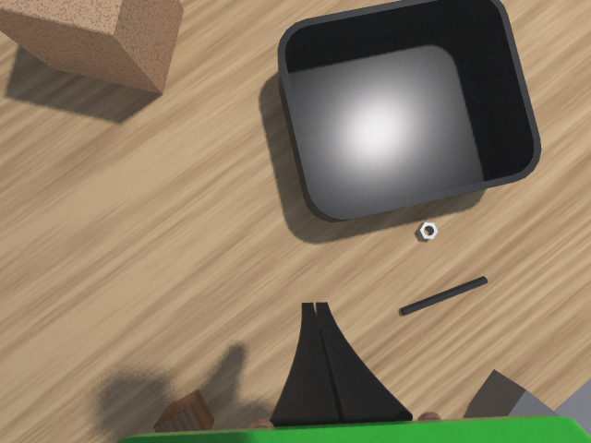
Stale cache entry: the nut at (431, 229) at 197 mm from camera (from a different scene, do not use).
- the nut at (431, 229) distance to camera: 256 mm
